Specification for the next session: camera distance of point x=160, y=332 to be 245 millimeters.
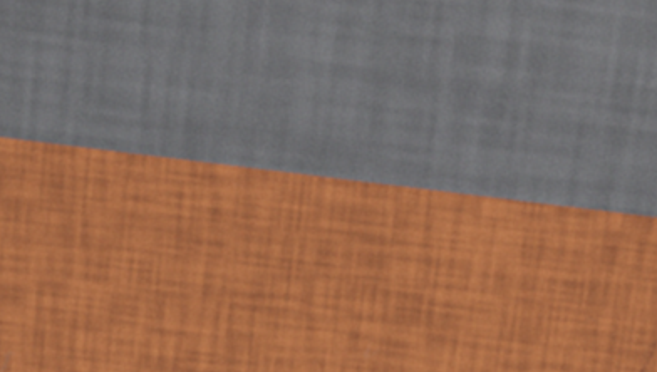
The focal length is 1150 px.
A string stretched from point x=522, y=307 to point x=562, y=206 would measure 28 millimeters.
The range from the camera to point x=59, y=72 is 296 millimeters.
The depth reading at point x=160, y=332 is 308 millimeters.
